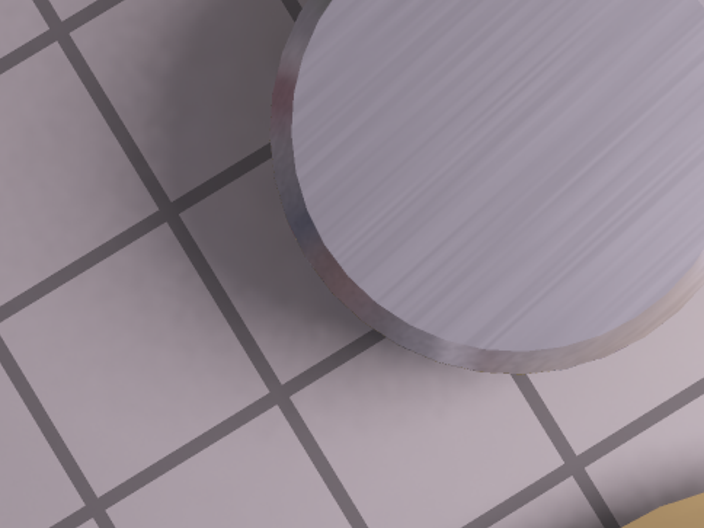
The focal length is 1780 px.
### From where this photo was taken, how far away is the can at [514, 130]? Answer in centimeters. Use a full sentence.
The z-distance from the camera to the can at [514, 130] is 30.3 cm.

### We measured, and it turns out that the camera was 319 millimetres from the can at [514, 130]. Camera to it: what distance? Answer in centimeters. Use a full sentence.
In camera coordinates, the can at [514, 130] has a depth of 31.9 cm.

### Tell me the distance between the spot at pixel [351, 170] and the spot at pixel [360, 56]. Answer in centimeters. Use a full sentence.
As the crow flies, the spot at pixel [351, 170] to the spot at pixel [360, 56] is 2.1 cm.

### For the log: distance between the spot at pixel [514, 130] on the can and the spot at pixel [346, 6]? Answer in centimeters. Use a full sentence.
Between the spot at pixel [514, 130] on the can and the spot at pixel [346, 6], the distance is 3.8 cm.

